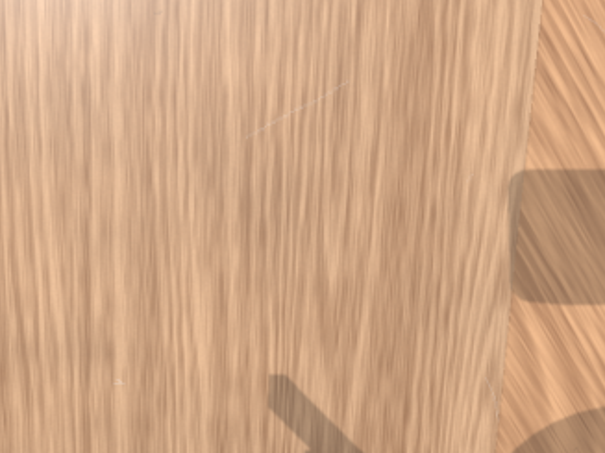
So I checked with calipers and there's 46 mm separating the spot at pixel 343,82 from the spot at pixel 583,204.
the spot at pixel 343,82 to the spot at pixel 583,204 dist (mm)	46
